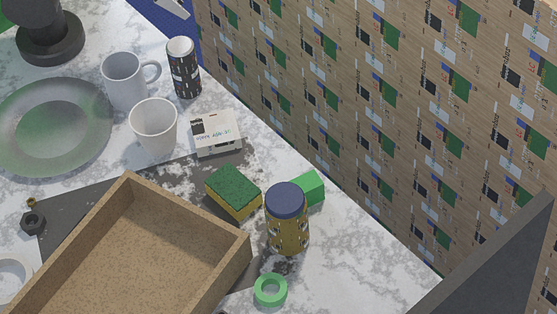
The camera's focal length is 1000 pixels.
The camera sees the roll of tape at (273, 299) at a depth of 1.64 metres.
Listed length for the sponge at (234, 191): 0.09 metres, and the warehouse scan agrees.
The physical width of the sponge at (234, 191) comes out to 0.06 metres.
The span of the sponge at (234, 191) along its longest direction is 0.09 metres.
